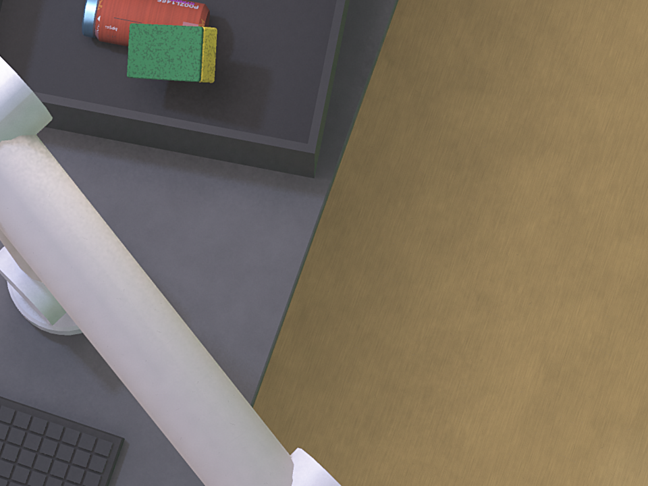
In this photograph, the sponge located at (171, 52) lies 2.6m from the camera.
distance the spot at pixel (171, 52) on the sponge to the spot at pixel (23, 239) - 0.59m
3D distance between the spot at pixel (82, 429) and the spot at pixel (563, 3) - 1.14m
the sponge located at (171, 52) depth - 2.6m
